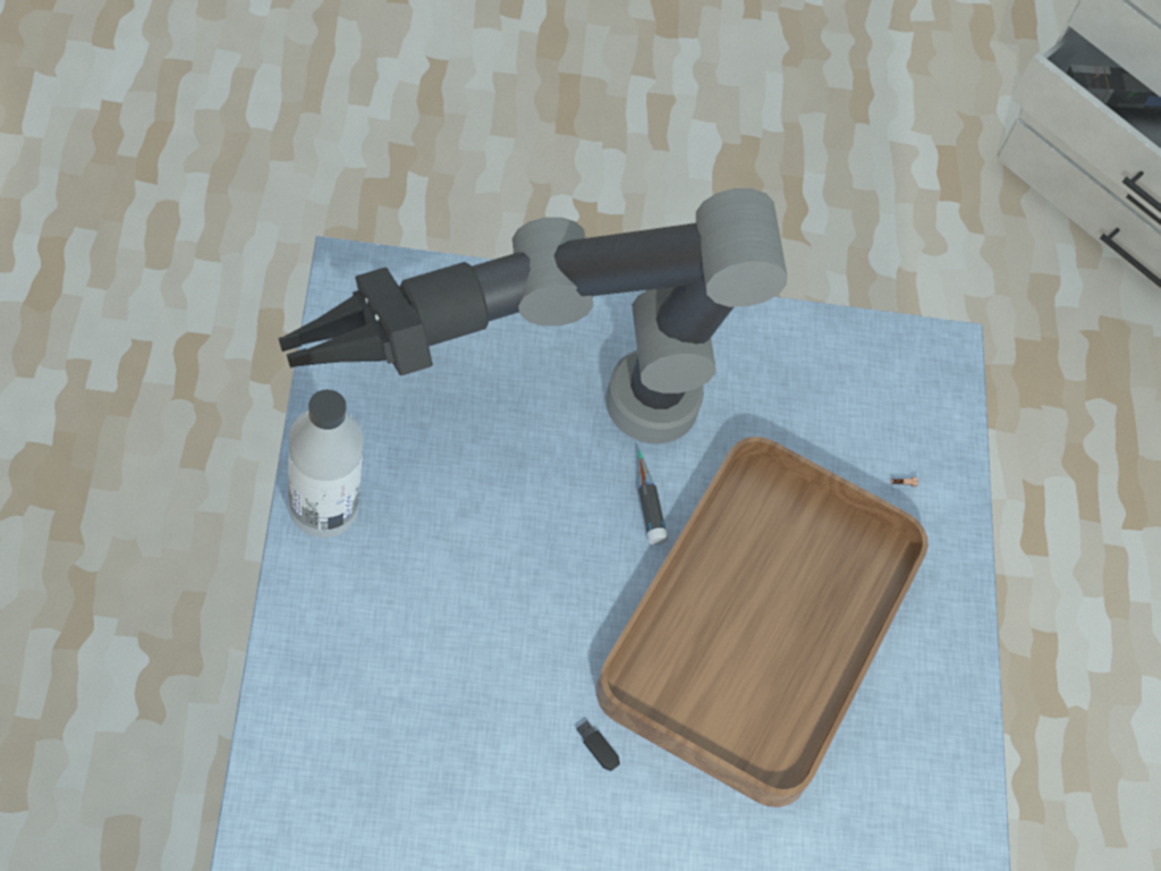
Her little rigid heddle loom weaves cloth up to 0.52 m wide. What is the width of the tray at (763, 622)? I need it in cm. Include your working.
Distance from the camera ≈ 162.8 cm
Edge pixels: (663, 562), (864, 676)
Apparent size = sqrt((864 - 663)^2 + (676 - 562)^2) = 231 px
Focal length ≈ 1880 px
Physical size = distance from the camera * apparent size / focal length = 162.8 * 231 / 1880 = 20.0 cm
